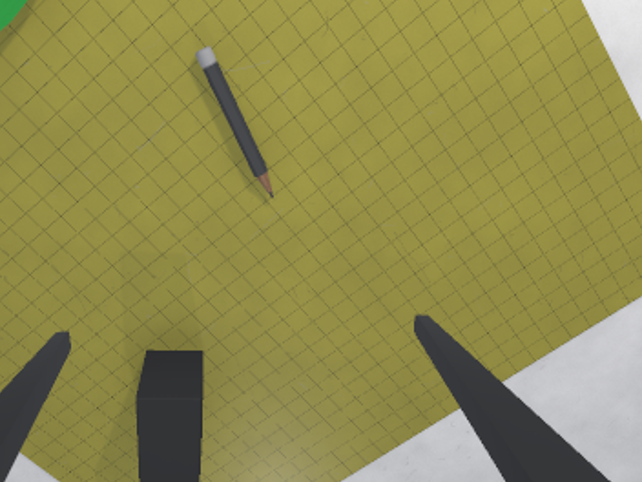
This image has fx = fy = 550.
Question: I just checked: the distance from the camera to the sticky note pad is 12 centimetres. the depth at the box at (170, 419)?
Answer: 33.2 centimetres

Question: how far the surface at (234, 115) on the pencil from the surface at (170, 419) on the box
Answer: 18.8 centimetres

